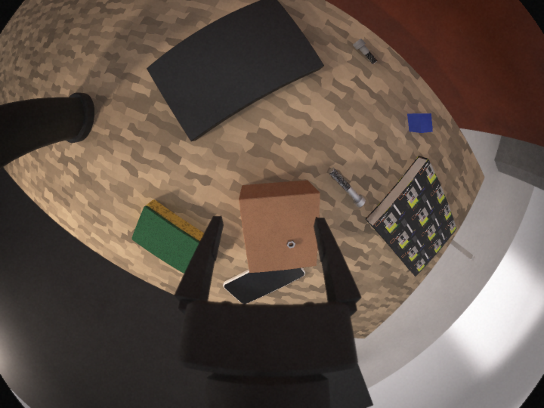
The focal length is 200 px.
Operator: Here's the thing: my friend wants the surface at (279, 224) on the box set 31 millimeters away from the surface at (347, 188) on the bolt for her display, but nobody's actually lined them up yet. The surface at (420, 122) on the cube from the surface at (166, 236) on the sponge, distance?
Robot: about 433 millimeters
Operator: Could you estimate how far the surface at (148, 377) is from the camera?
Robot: about 303 millimeters
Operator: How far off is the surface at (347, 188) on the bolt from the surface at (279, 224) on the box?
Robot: about 122 millimeters
